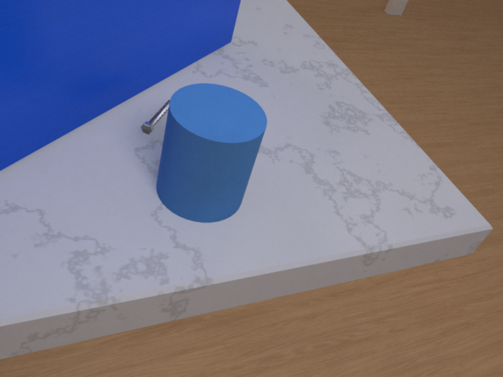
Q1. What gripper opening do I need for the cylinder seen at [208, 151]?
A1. 43 millimetres.

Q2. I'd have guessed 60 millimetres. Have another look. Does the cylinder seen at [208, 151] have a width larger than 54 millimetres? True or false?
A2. False.

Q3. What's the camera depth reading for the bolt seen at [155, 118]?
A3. 293 millimetres.

